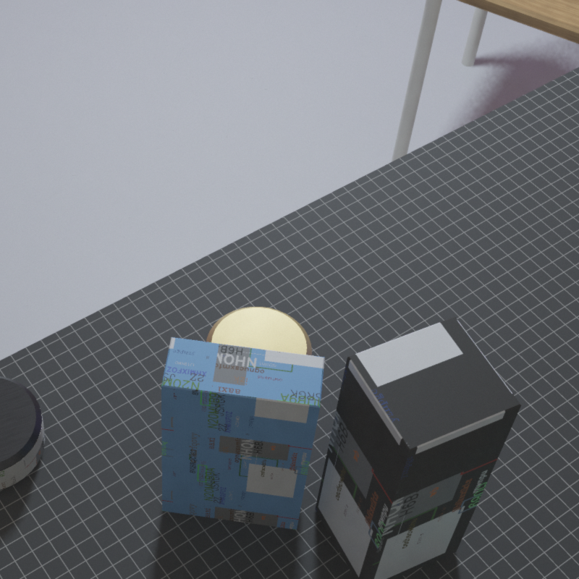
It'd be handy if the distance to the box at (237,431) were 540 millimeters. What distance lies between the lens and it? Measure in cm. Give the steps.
Physical size ≈ 9.8 cm
Edge pixels: (161, 423), (313, 443)
Size in the image = √((313 - 161)² + (443 - 423)²) = 153 px
Focal length ≈ 1120 px
Depth = focal length · physical size / size in the image = 1120 · 9.8 / 153 = 71.7 cm
